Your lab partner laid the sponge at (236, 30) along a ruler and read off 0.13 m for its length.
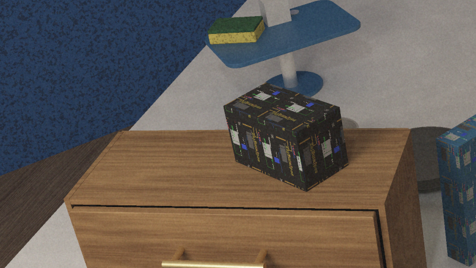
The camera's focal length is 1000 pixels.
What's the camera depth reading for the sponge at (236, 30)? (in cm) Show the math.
Real size = 13.0 cm (from the question)
Edge pixels: (207, 31), (264, 28)
Size in pixels = sqrt((264 - 207)^2 + (31 - 28)^2) = 57 px
Distance from the camera = focal length * real size / size in pixels = 1000 * 13.0 / 57 = 228.1 cm
